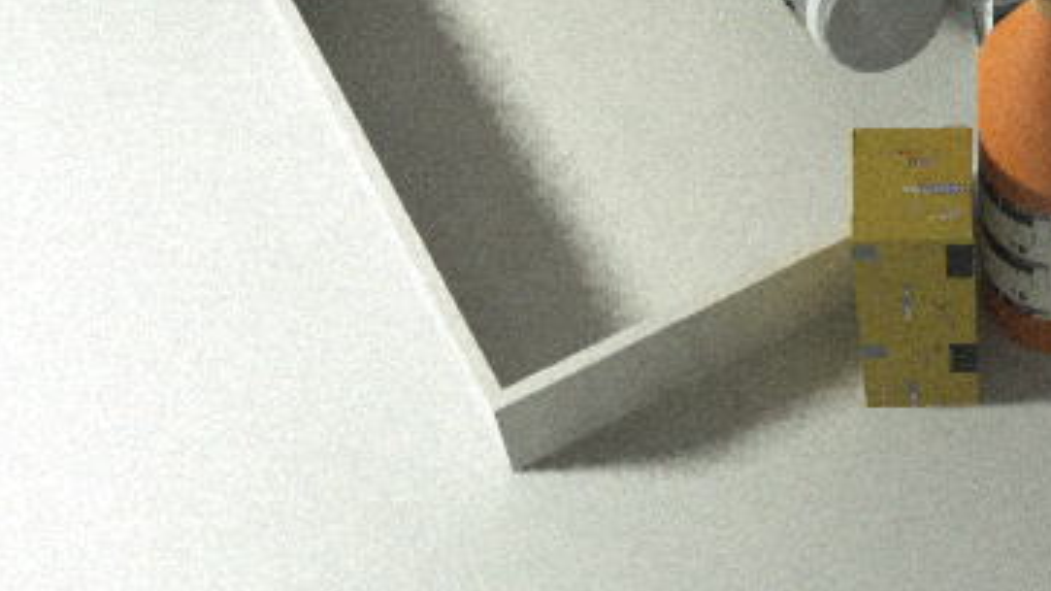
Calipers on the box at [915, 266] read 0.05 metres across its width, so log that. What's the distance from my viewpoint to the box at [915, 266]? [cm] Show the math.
True size = 5.0 cm (from the question)
Endpoints: (854, 269), (974, 266)
Size in pixels = √((974 - 854)² + (269 - 266)²) = 120 px
Focal length ≈ 2740 px
Distance = focal length × true size / size in pixels = 2740 × 5.0 / 120 = 114.2 cm
